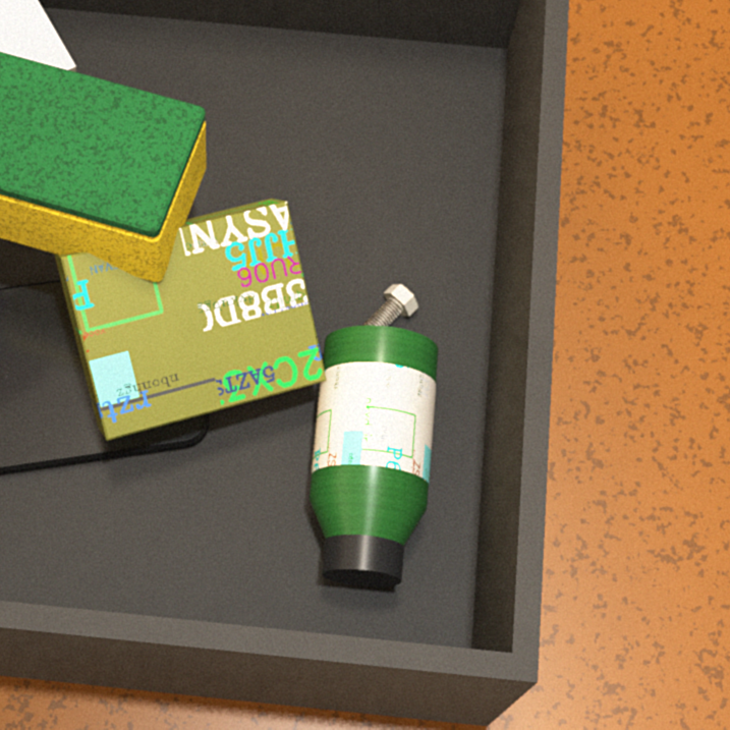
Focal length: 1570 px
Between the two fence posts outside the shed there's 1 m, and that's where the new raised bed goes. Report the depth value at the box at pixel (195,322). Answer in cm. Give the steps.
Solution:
Actual size: about 8.9 cm
Endpoints: (78, 347), (306, 288)
Size in pixels = sqrt((306 - 78)^2 + (347 - 288)^2) = 236 px
Distance = focal length * actual size / size in pixels = 1570 * 8.9 / 236 = 59.2 cm
